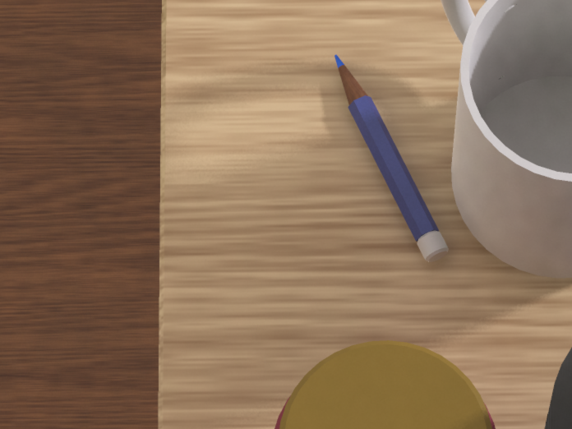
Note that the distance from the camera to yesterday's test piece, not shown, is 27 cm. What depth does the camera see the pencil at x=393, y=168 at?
121.3 cm.
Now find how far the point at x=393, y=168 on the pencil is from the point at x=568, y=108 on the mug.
7.4 cm.
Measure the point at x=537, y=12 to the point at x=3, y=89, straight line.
113 cm.
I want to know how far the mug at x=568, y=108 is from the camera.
122.5 cm.
